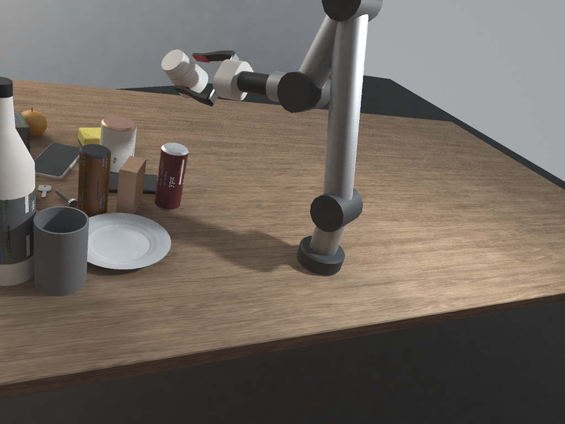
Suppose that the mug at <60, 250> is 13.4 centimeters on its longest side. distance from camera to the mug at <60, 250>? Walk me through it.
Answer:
True size = 13.4 cm (as stated)
Opposite edges: (61, 206), (61, 296)
Apparent size = 296 - 206 = 90 px
Focal length ≈ 470 px
Distance = focal length × true size / apparent size = 470 × 13.4 / 90 = 70.0 cm
